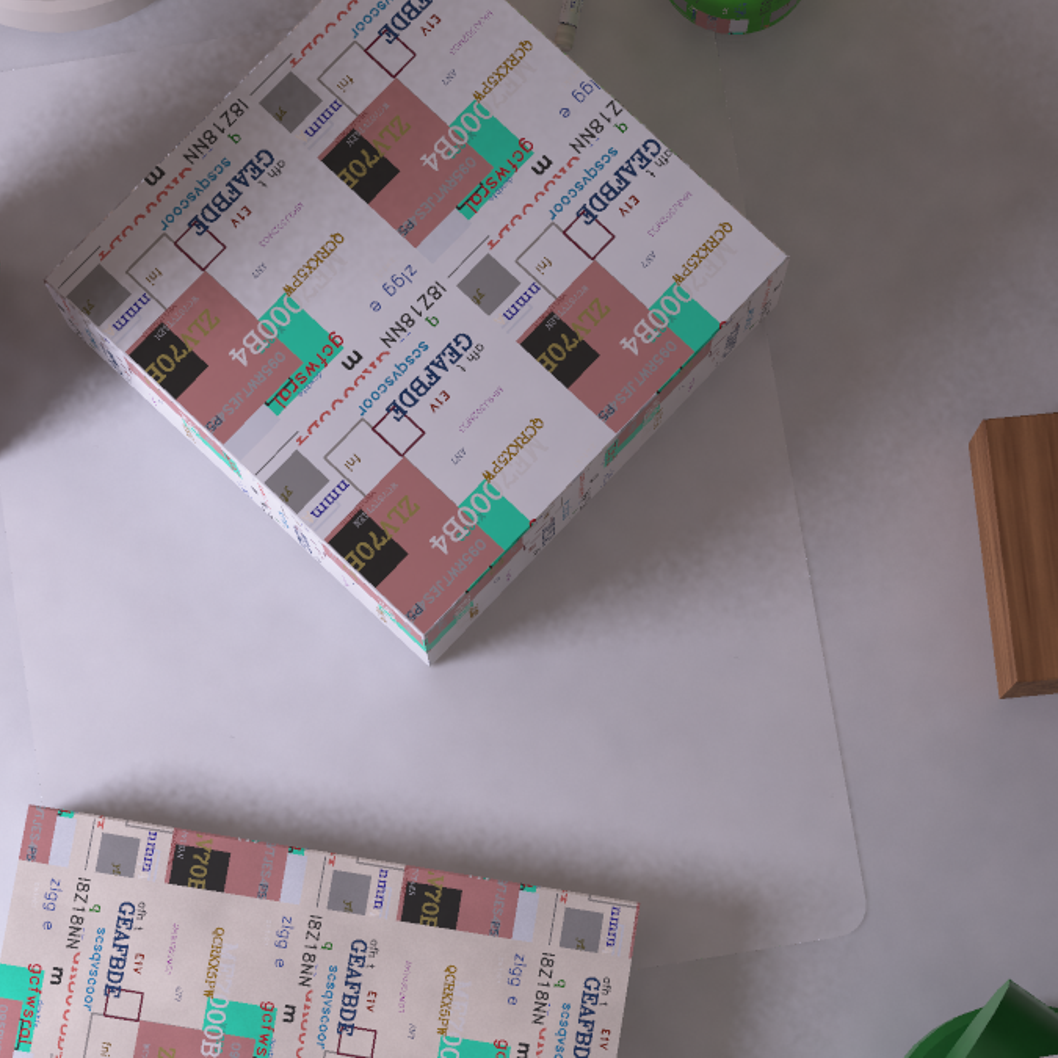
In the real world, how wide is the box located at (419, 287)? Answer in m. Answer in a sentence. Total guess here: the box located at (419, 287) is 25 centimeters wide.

For the box located at (419, 287), the width is 0.21 m.

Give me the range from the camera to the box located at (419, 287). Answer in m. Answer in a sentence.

The box located at (419, 287) is at a depth of 1.46 m.

